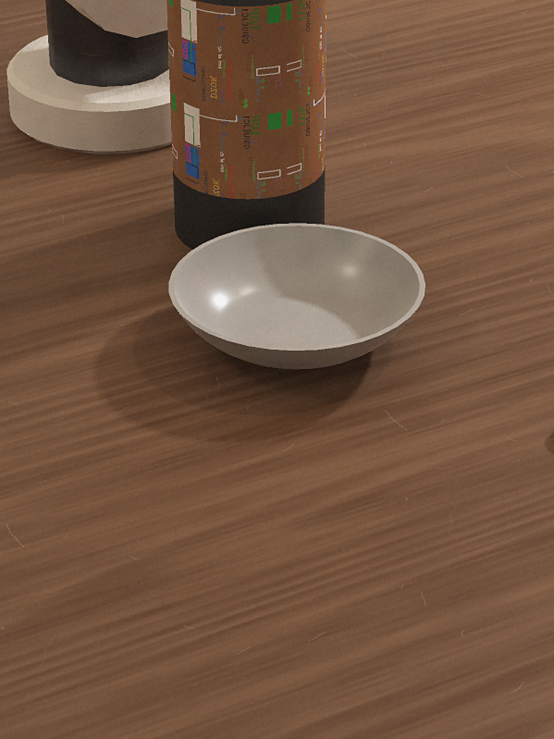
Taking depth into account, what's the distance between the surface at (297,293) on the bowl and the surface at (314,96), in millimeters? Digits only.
111

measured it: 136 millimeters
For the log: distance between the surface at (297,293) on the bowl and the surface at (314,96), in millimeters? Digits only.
136

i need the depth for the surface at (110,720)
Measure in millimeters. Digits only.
1088

